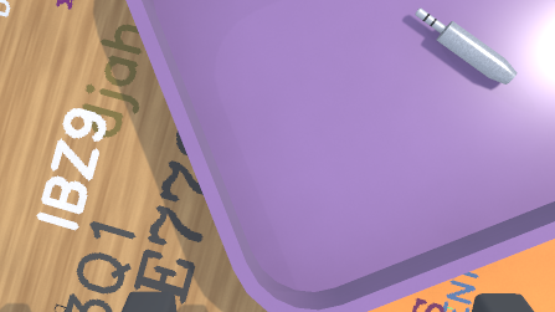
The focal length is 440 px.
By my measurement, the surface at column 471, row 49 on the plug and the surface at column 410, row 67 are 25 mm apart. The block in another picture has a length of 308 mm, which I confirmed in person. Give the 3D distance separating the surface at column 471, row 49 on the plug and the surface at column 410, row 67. 25 mm
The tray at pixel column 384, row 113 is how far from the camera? 194 mm from the camera.
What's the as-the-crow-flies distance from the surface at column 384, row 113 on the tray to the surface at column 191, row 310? Straight line: 124 mm.
